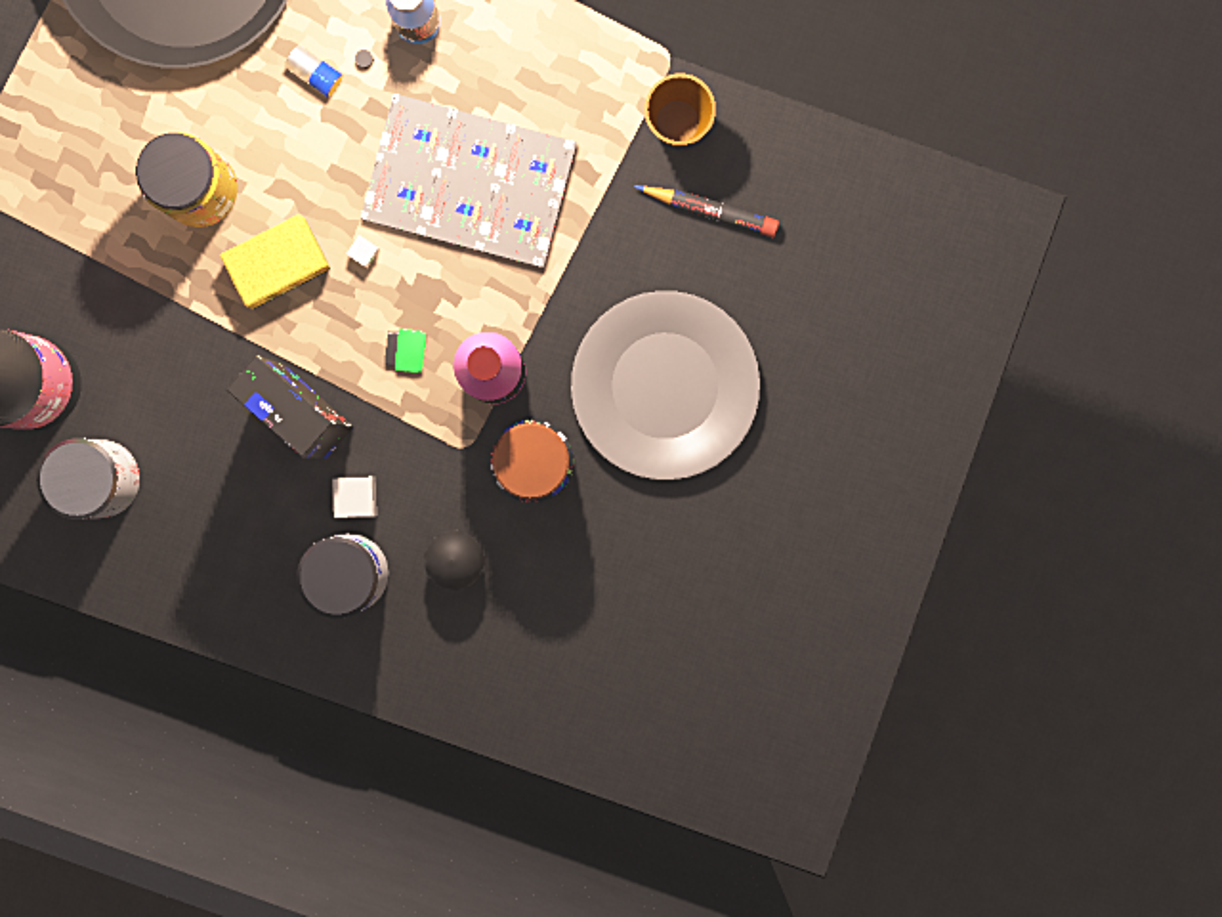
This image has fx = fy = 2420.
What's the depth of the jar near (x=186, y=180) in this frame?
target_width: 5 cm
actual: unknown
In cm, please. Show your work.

Physical size ≈ 7.0 cm
Endpoints: (163, 210), (210, 148)
Apparent size = √((210 - 163)² + (210 - 148)²) = 78 px
Depth = focal length · physical size / apparent size = 2420 · 7.0 / 78 = 217.2 cm
